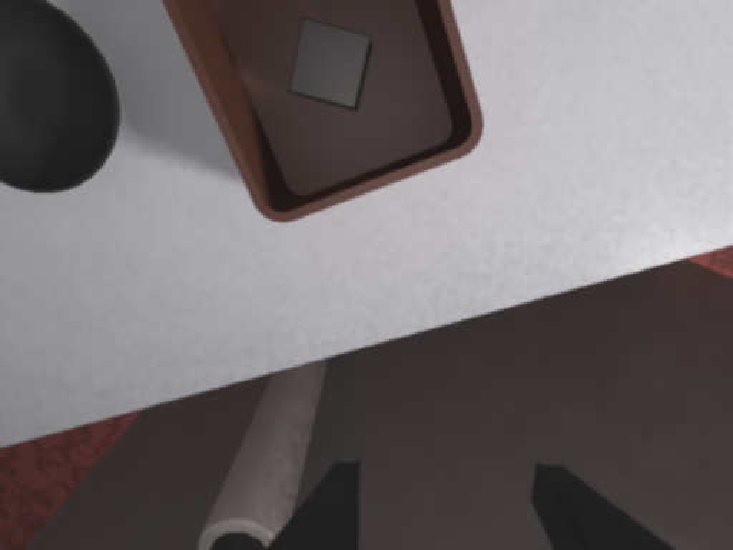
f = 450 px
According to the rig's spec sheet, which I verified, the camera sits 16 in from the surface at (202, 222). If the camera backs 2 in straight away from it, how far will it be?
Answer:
18 in.
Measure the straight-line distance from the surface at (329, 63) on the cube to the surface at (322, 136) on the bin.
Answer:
Around 2.8 in.
